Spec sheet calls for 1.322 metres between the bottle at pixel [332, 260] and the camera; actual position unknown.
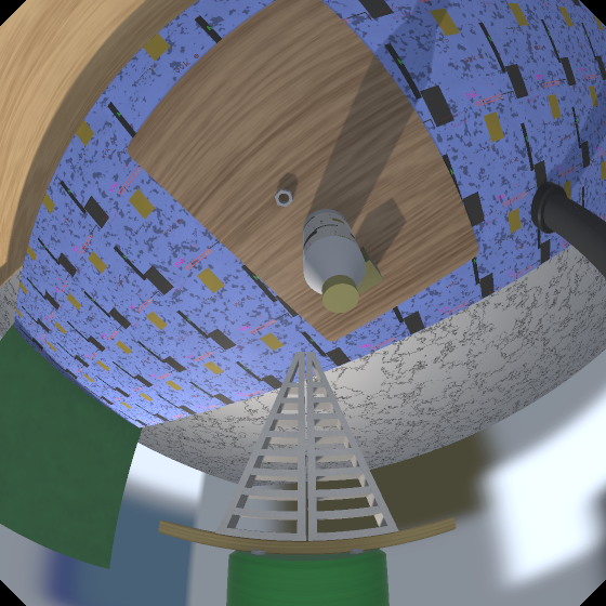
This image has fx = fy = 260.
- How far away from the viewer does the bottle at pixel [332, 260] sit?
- roughly 0.216 metres
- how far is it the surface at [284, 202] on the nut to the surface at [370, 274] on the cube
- roughly 0.141 metres
